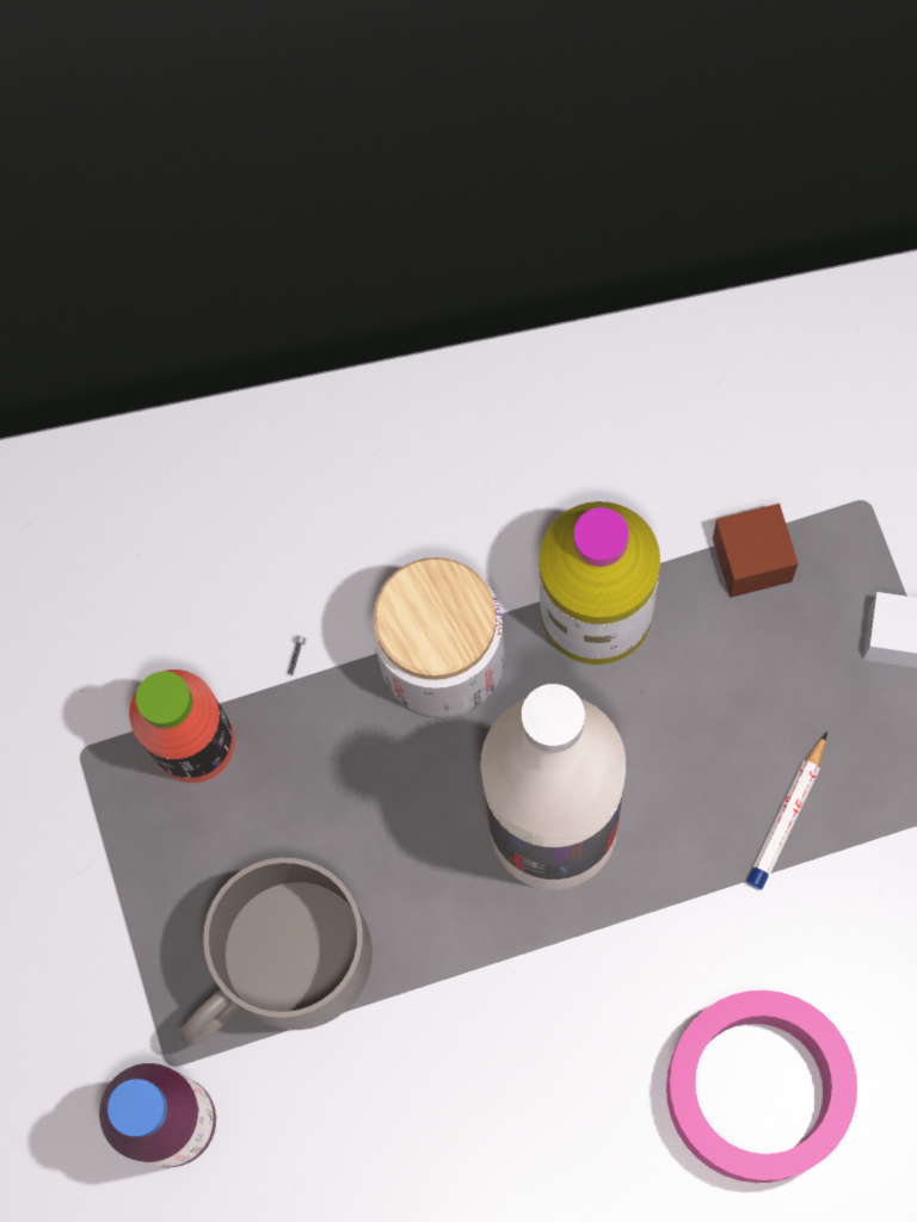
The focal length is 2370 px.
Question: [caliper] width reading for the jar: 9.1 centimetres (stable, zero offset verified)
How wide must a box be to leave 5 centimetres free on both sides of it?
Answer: 19.1 centimetres

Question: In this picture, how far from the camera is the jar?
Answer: roughly 164.8 centimetres

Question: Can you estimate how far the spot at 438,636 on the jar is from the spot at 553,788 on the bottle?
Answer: roughly 21.9 centimetres

